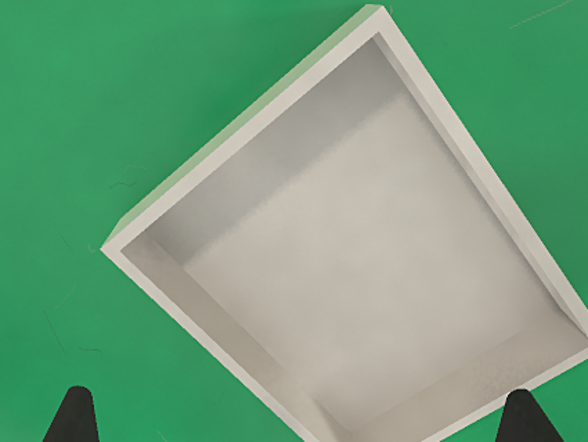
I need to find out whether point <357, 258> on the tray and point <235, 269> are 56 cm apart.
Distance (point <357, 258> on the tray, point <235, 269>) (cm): 5
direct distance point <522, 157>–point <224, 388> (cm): 16
